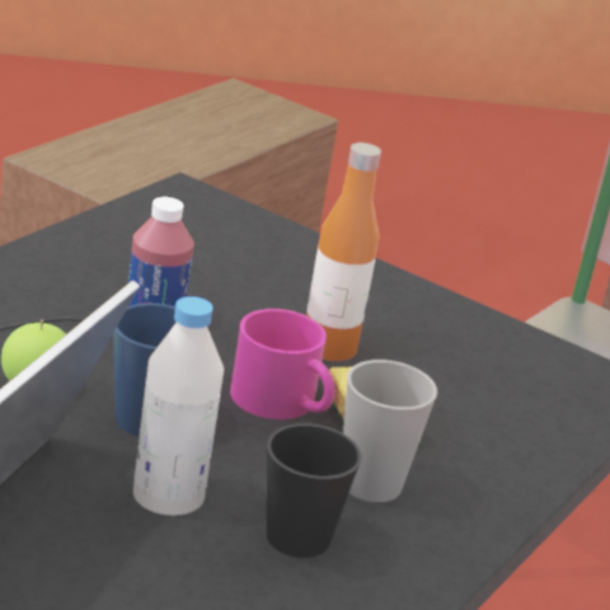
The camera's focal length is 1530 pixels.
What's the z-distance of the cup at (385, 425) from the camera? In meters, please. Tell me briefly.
About 1.36 m from the camera.
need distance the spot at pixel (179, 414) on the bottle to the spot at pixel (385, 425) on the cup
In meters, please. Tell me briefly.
Approximately 0.19 m.
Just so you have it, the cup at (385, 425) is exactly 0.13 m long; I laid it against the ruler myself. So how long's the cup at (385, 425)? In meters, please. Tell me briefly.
Using the given value, 0.13 m.
